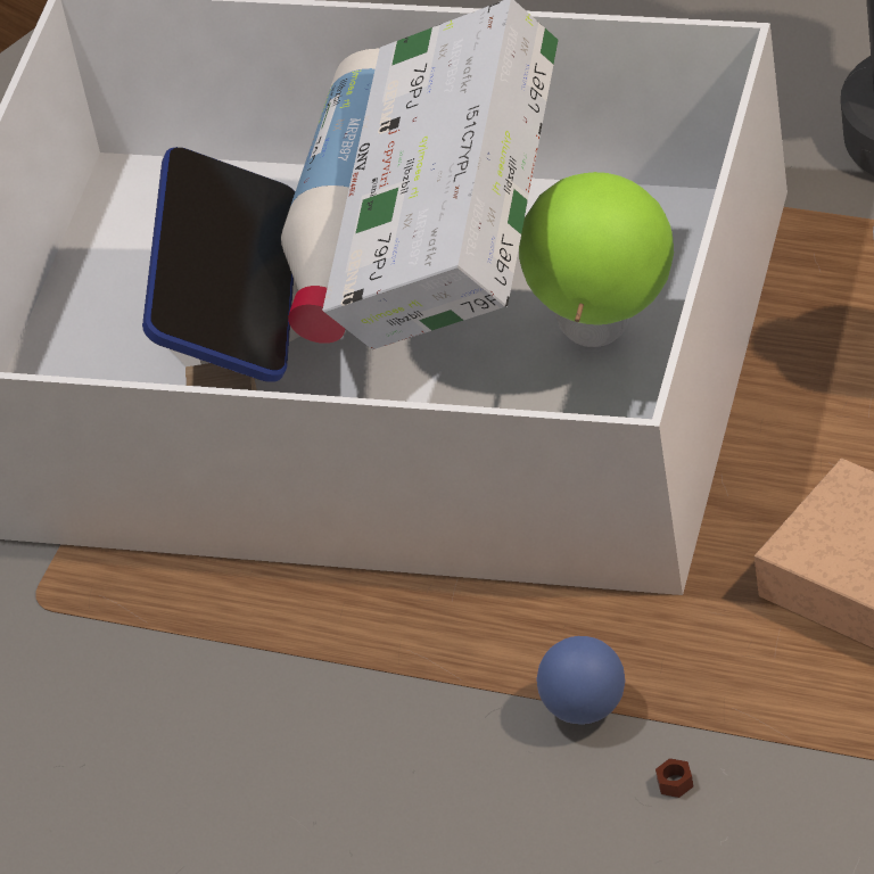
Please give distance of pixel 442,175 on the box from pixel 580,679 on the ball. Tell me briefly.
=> Looks like 0.27 m.
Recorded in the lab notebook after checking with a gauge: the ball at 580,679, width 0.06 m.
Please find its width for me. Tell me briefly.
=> From what you told me, 0.06 m.
